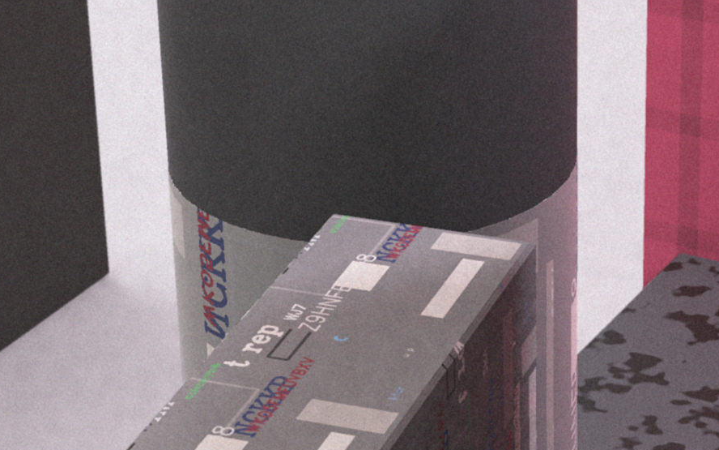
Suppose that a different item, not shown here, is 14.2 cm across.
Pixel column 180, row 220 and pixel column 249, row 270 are 2.2 cm apart.
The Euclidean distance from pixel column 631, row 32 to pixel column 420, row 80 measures 266.1 cm.
